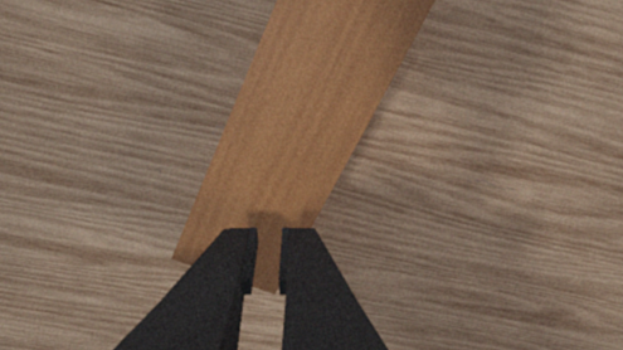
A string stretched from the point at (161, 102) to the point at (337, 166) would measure 6.3cm.
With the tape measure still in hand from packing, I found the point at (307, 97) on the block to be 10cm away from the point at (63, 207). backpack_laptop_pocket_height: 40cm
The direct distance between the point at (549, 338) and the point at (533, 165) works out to 8.8cm.
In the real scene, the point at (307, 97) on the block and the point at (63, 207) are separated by 10cm, point to point.
